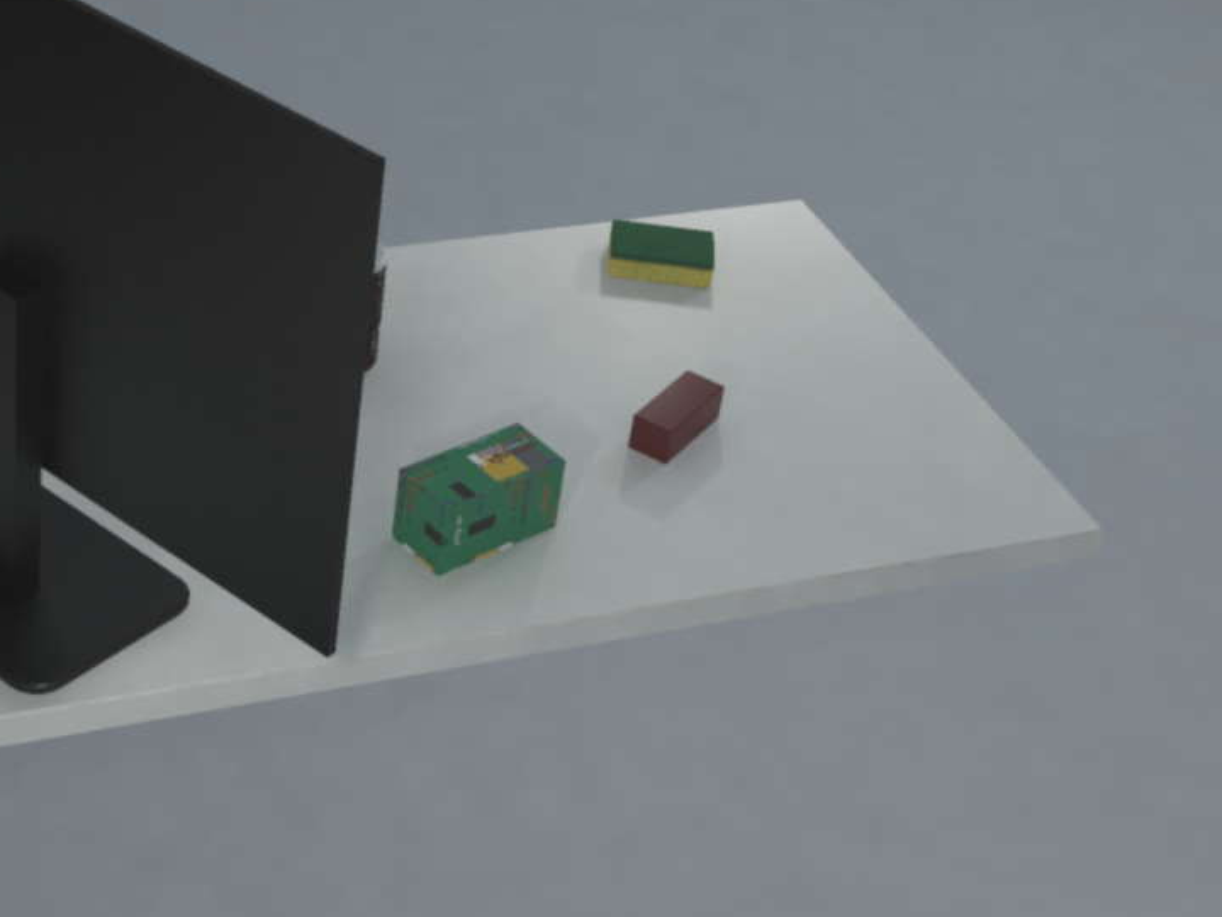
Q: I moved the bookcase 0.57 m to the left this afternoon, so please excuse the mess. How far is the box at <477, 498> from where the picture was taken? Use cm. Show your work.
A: Physical size ≈ 8.6 cm
Endpoints: (457, 446), (499, 548)
Apparent size = √((499 − 457)² + (548 − 446)²) = 110 px
Focal length ≈ 2500 px
Distance = focal length × physical size ÷ apparent size = 2500 × 8.6 ÷ 110 = 195.5 cm
